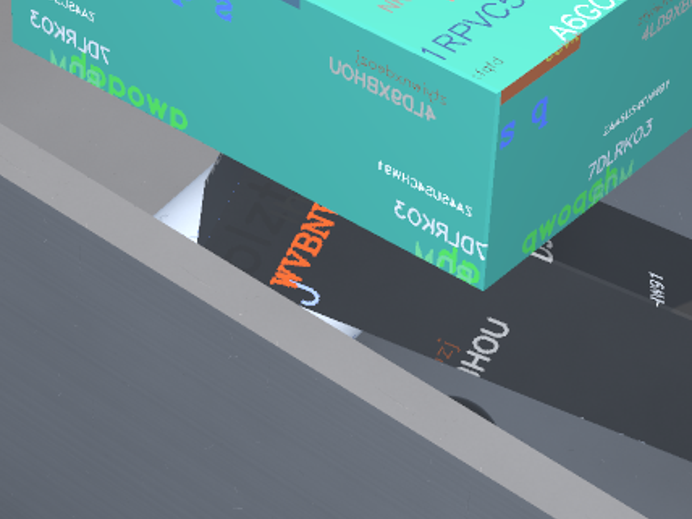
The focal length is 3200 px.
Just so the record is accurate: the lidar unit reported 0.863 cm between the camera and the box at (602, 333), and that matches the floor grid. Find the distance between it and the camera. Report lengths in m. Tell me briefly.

That 0.863 cm doesn't fit this picture. I'd estimate 0.863 m.

